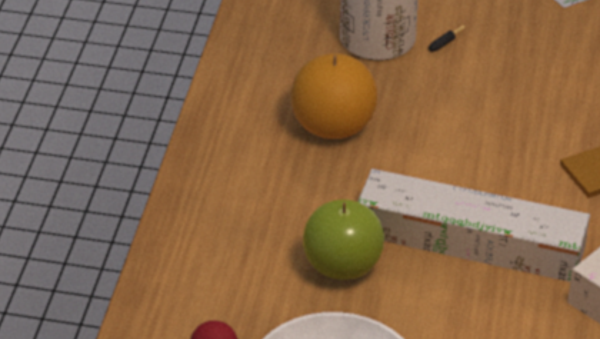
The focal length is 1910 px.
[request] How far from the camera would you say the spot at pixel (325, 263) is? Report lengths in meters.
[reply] 1.59 m
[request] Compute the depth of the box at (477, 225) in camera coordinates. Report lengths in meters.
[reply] 1.62 m
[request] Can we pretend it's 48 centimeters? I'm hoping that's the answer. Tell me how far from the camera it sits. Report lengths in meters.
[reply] 1.62 m
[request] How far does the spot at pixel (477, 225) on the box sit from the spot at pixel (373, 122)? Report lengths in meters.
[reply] 0.2 m
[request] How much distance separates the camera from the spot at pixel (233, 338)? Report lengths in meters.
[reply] 1.53 m
